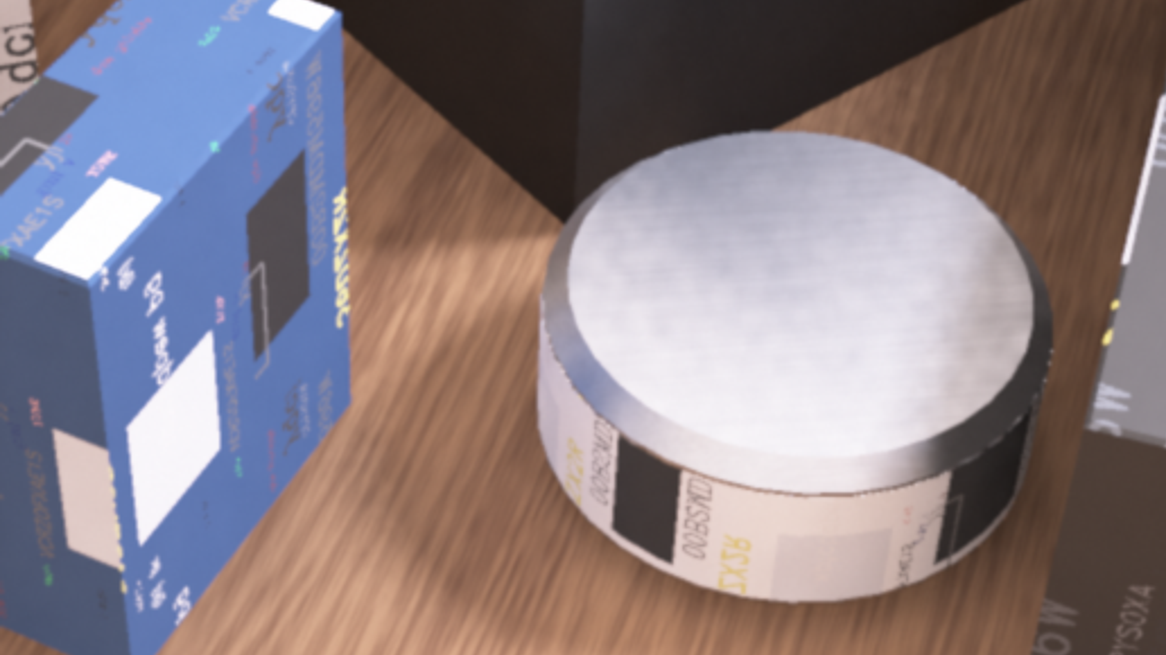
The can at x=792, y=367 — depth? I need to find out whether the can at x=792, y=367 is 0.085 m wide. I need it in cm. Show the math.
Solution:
Actual size ≈ 8.2 cm
Edge pixels: (541, 340), (1042, 396)
Apparent size = √((1042 - 541)² + (396 - 340)²) = 504 px
Focal length ≈ 2820 px
Distance from the camera = focal length × actual size / apparent size = 2820 × 8.2 / 504 = 45.9 cm
